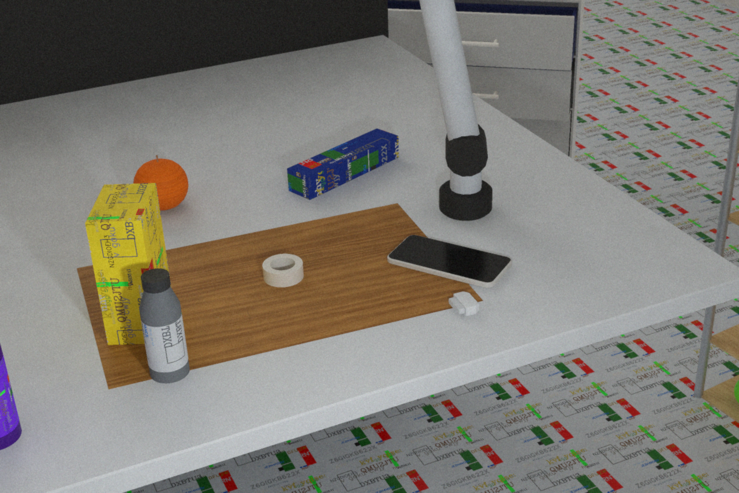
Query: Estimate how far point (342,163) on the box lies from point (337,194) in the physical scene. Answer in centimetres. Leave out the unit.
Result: 4.9
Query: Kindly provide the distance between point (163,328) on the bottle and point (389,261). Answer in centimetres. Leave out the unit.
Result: 35.1
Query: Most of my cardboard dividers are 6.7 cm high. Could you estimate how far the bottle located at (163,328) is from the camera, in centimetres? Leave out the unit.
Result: 114.7
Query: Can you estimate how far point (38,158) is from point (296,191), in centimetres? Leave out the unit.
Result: 45.1
